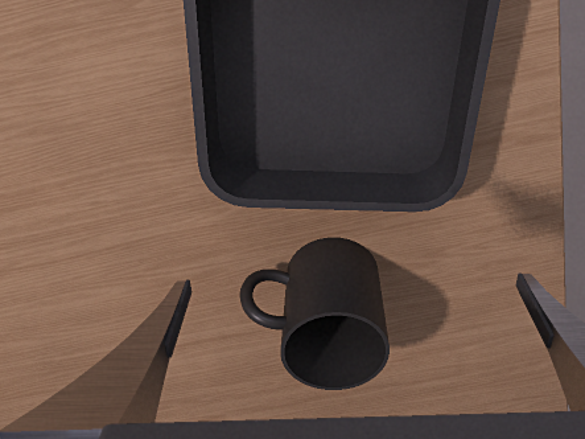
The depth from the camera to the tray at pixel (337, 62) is 36.8 cm.
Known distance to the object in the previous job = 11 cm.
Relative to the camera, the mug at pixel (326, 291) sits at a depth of 39.7 cm.
